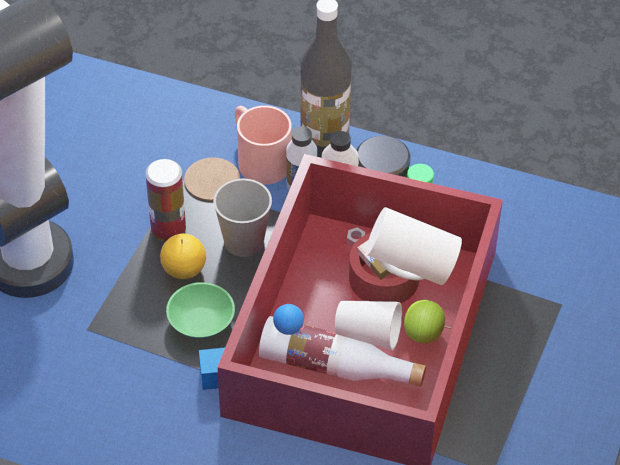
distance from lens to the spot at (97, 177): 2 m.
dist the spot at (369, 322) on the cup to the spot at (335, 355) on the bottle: 0.05 m
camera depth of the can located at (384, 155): 1.99 m
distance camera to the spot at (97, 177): 2 m
